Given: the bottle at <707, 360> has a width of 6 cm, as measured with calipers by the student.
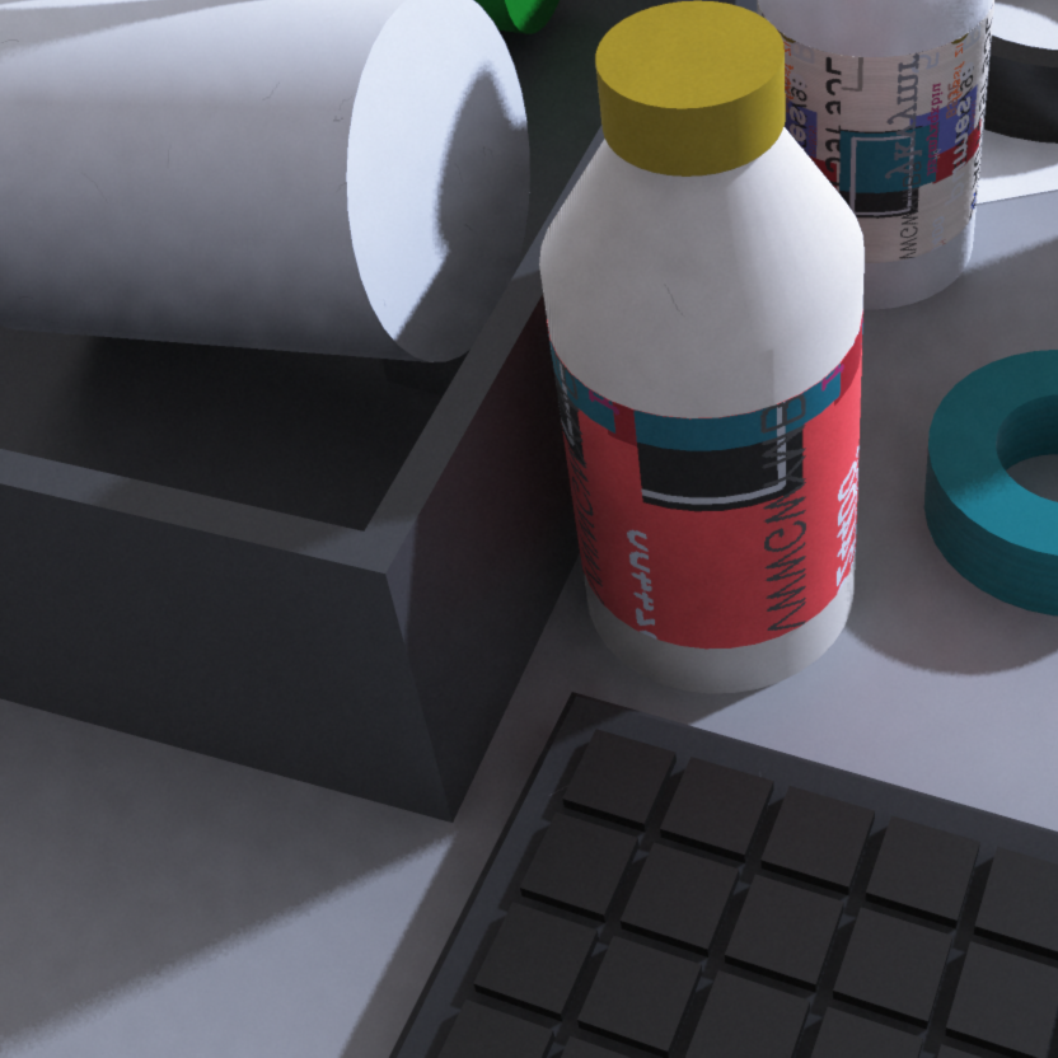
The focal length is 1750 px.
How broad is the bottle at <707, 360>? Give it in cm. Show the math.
Actual size ≈ 6.0 cm (as stated)
So the width is 6.0 cm.
